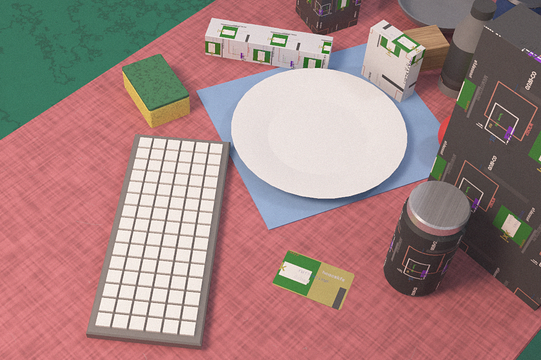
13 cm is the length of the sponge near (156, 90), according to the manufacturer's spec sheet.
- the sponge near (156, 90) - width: 8.8 cm
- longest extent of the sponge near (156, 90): 13 cm
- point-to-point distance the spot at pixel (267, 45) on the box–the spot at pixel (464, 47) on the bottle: 34.5 cm
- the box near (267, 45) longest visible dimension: 23.5 cm
